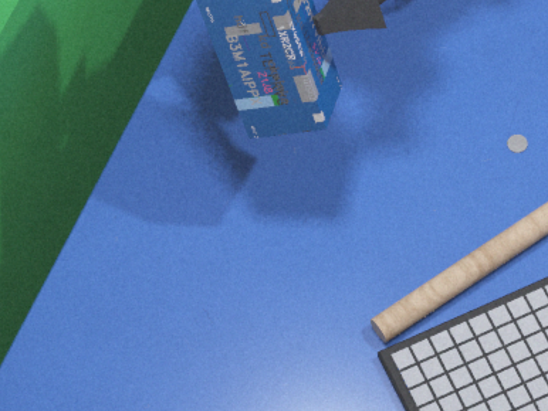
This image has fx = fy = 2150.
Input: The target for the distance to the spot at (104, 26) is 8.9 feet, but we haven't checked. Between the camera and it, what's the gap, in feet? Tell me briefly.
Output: Roughly 7.1 feet.
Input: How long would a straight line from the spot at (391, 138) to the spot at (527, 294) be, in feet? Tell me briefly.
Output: Estimated: 0.7 feet.
